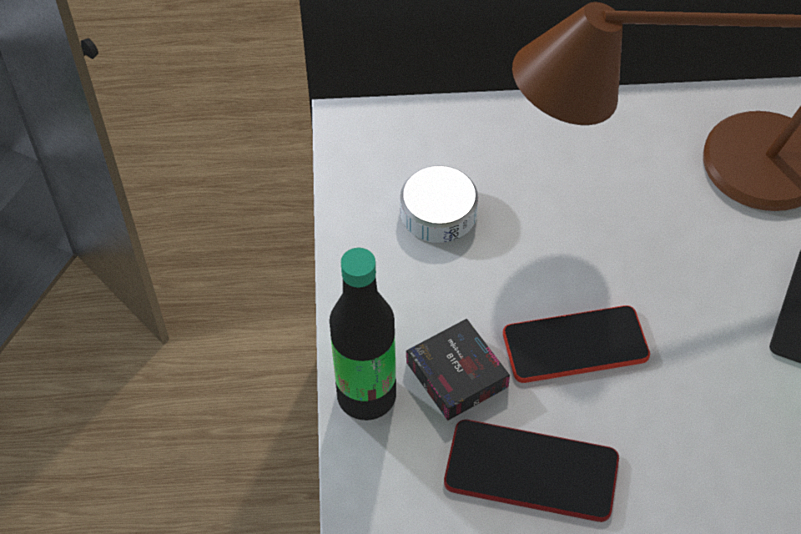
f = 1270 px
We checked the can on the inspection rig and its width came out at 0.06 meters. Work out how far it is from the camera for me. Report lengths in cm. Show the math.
Real span = 6.0 cm (as stated)
Endpoints: (400, 204), (477, 204)
Span in the image = 477 - 400 = 77 px
Distance = focal length * real span / span in the image = 1270 * 6.0 / 77 = 99.0 cm
